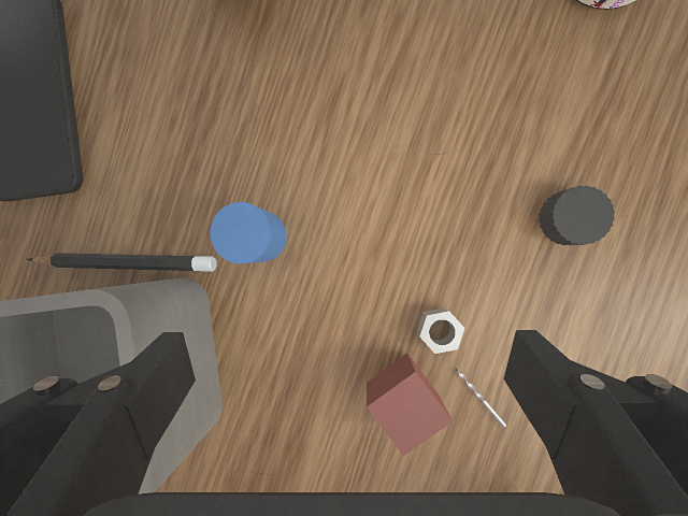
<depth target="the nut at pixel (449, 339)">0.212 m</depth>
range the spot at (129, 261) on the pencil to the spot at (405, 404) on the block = 0.211 m
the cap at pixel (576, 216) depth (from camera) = 0.198 m
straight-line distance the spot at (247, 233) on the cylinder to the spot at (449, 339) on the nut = 0.148 m
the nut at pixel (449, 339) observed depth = 0.212 m
